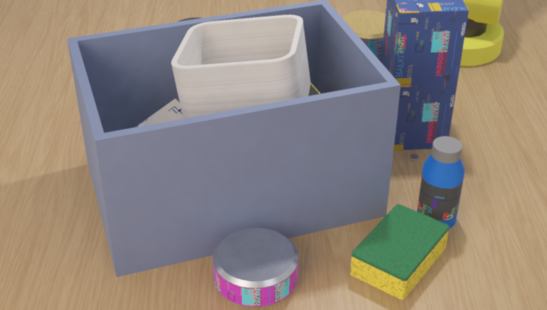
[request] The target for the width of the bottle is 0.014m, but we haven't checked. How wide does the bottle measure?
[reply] 0.042m.
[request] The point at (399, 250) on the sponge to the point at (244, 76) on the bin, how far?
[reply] 0.232m.
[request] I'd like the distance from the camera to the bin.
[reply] 0.805m.
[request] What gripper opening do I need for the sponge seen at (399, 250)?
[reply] 0.067m.
